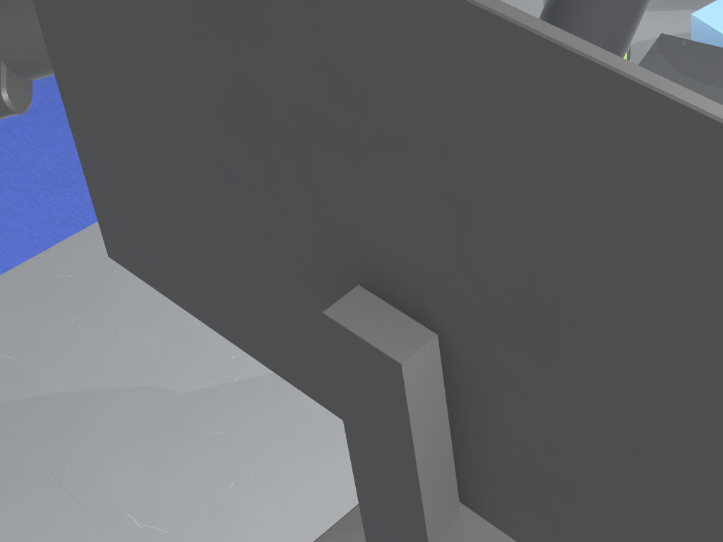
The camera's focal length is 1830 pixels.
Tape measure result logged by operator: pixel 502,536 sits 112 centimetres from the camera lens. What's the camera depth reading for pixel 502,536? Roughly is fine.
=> That's 112 centimetres.
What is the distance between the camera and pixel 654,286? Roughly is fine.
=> 72 centimetres from the camera.
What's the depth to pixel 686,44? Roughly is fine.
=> Depth: 140 centimetres.
